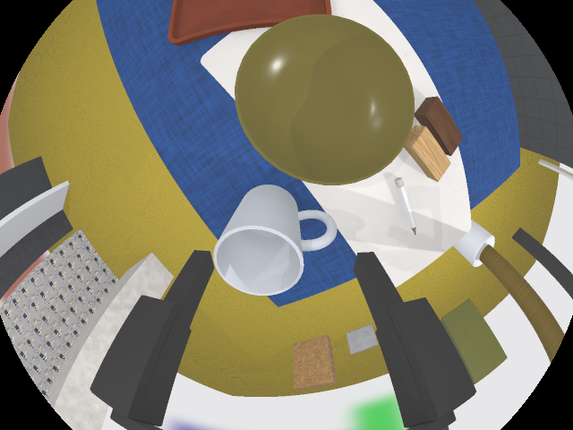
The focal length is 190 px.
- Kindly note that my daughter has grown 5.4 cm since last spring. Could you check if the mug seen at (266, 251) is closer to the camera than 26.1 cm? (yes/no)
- Yes
